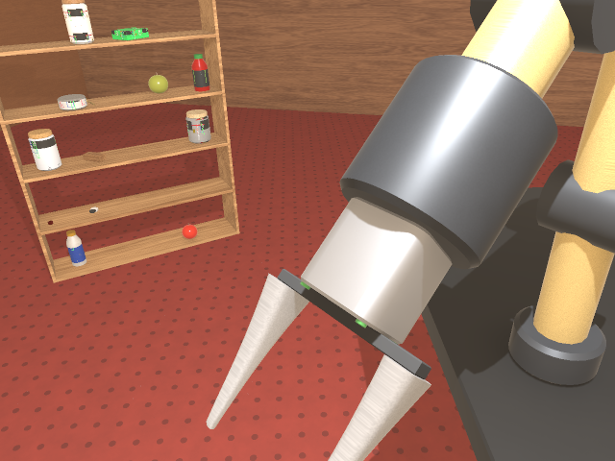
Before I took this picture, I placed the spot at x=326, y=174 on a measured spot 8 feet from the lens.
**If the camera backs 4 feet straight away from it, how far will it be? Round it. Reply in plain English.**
That would be 12 feet.

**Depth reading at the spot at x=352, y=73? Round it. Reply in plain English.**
The camera is 11 feet from the spot at x=352, y=73.

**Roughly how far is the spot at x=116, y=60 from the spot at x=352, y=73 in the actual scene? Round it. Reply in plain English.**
6 feet

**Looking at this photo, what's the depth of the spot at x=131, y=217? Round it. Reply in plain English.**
It's 7 feet away.

